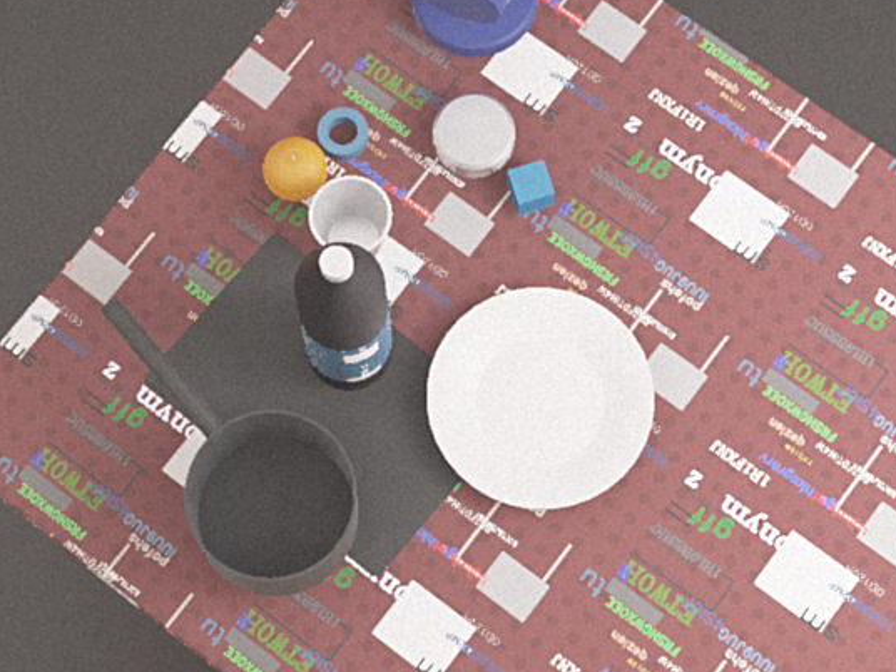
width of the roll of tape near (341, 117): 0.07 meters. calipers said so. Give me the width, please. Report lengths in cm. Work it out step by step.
Actual span ≈ 7.0 cm (given)
Answer: 7.0 cm
